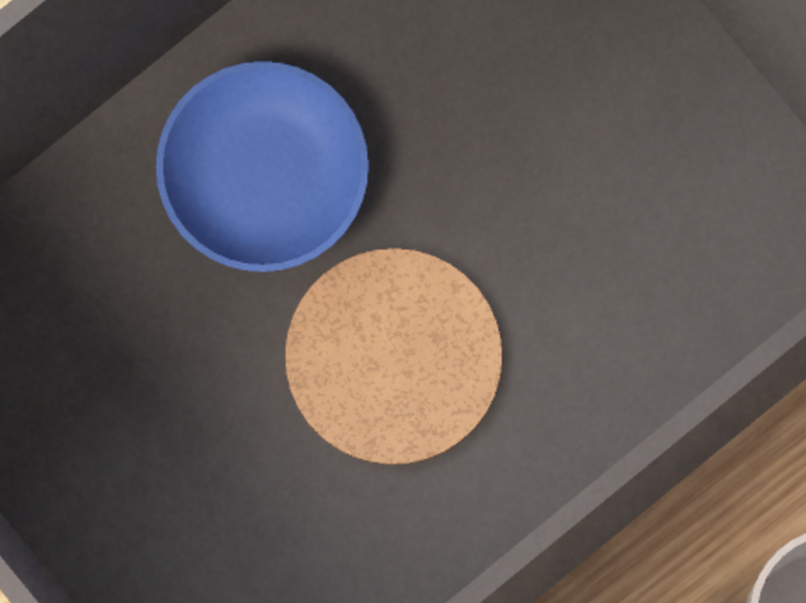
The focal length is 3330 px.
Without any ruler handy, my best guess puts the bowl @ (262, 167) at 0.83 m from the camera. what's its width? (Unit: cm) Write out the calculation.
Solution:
Distance ≈ 145.5 cm
Opposite edges: (187, 92), (335, 240)
Apparent span = √((335 − 187)² + (240 − 92)²) = 209 px
Real span = distance × apparent span / focal length = 145.5 × 209 / 3330 = 9.1 cm
